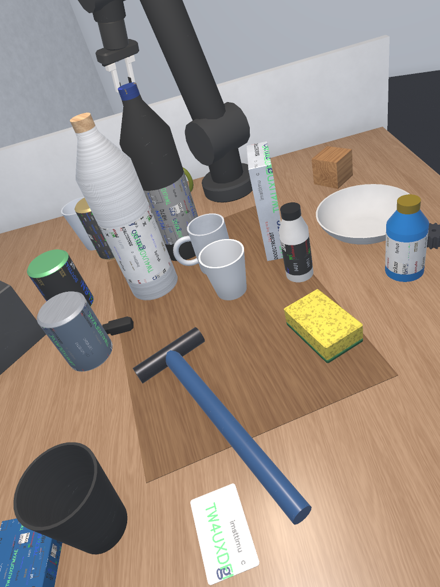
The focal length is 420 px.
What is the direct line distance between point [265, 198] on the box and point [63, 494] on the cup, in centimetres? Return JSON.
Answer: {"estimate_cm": 49}
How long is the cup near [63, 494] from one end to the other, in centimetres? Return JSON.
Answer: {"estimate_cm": 12}
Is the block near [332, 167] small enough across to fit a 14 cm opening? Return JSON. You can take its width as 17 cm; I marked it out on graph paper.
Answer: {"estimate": false}
